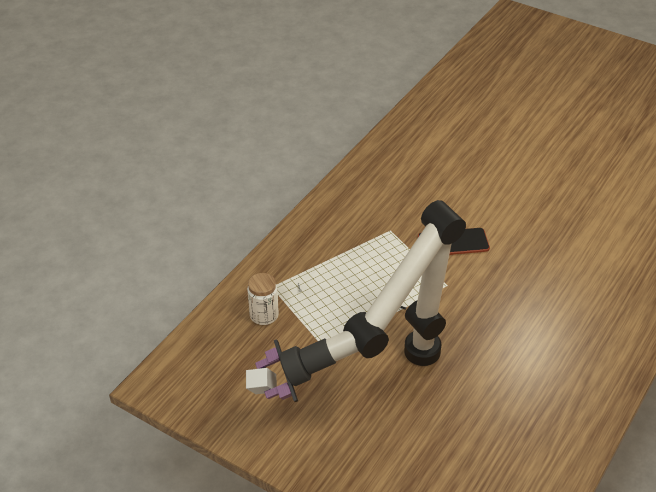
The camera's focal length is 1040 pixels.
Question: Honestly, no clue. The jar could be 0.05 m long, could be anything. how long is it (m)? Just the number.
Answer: 0.11

